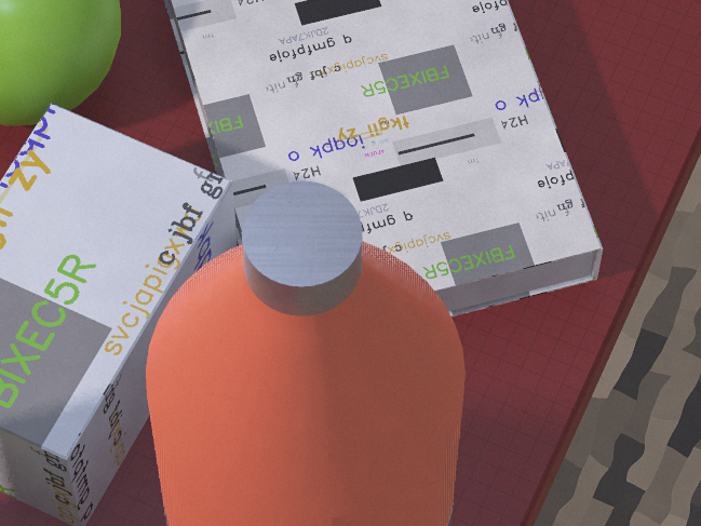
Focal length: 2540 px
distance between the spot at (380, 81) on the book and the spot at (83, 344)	6.9 inches
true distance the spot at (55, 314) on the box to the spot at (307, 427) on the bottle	10 inches
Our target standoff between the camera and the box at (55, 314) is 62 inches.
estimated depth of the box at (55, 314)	35.3 inches
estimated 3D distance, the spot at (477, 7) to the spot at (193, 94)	4.7 inches
